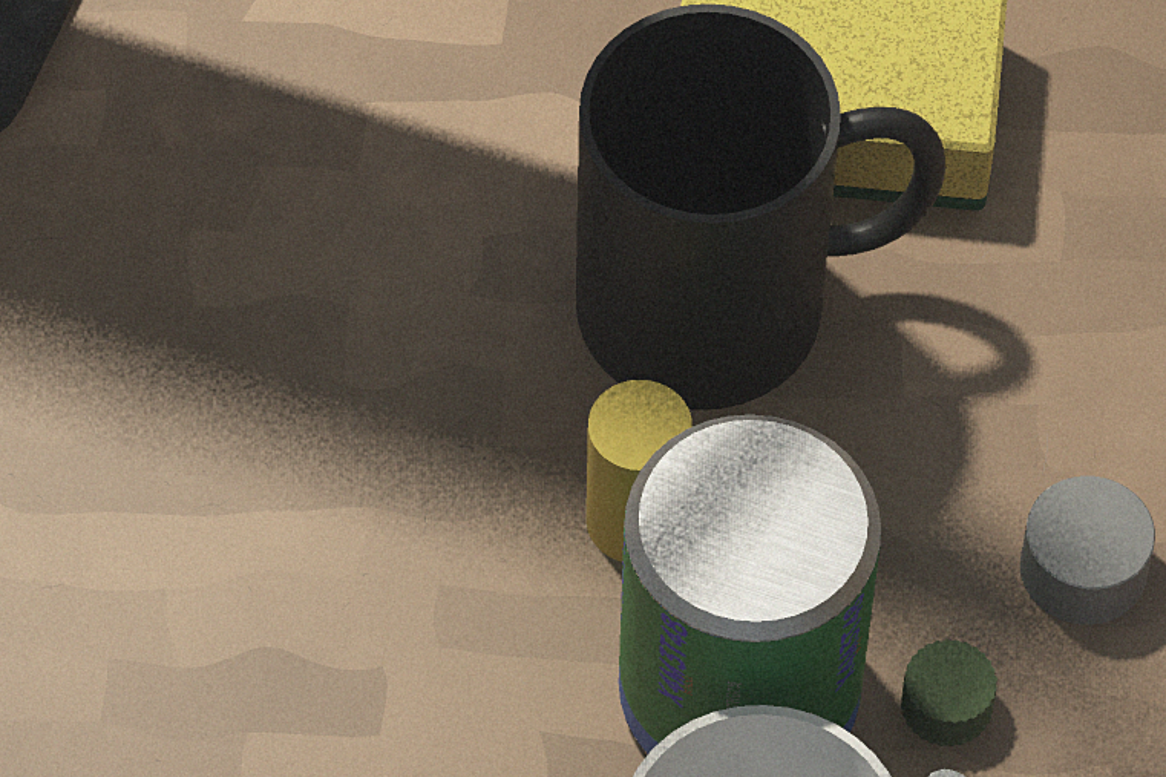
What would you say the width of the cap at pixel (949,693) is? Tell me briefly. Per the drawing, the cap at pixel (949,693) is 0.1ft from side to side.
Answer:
0.1ft wide.
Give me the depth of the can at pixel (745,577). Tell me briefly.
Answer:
5.2ft from the camera.
